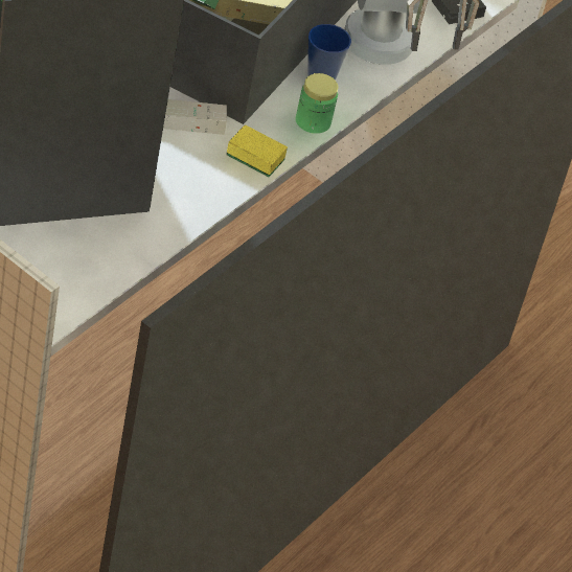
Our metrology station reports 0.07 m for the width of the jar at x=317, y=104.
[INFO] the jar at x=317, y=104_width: 0.07 m
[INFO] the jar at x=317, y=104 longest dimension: 0.12 m
